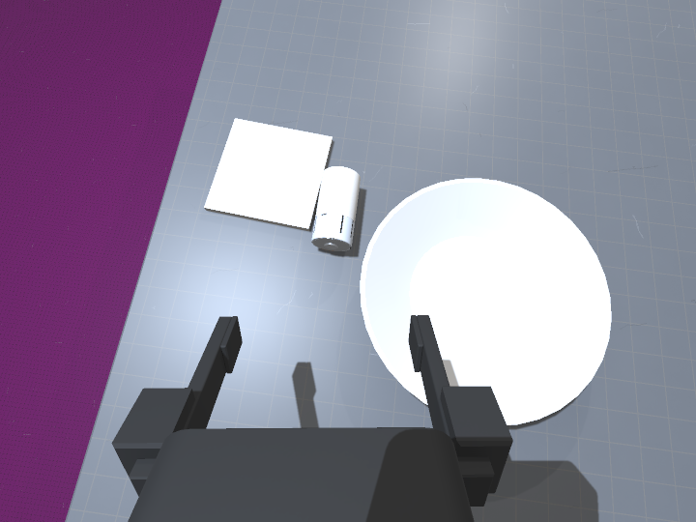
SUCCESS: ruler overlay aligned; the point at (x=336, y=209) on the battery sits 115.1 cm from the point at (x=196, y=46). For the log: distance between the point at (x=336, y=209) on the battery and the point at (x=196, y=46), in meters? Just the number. 1.151
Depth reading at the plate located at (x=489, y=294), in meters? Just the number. 0.22
